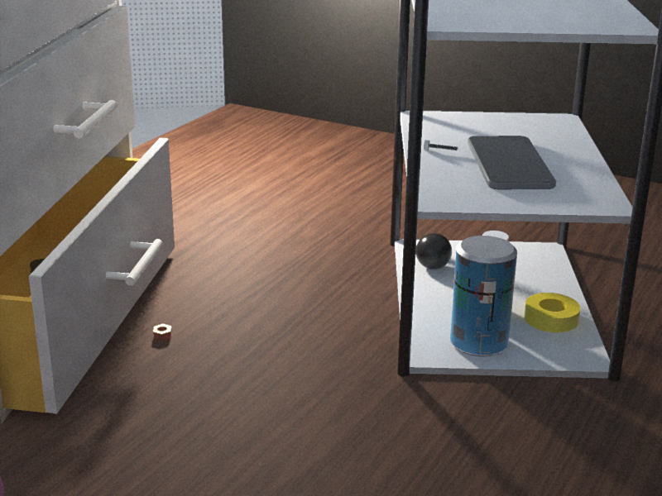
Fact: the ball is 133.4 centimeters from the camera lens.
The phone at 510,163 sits 117.3 centimeters from the camera.
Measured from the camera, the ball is 133.4 centimeters away.
